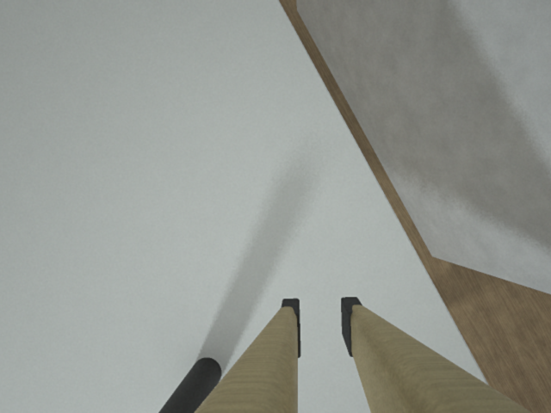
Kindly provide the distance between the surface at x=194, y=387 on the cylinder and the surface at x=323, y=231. 0.179 m
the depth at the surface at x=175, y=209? 0.29 m
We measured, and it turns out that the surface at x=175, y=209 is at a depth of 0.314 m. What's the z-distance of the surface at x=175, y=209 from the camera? 0.314 m
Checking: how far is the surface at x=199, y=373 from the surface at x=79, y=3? 0.442 m
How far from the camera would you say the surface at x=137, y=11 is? 0.328 m
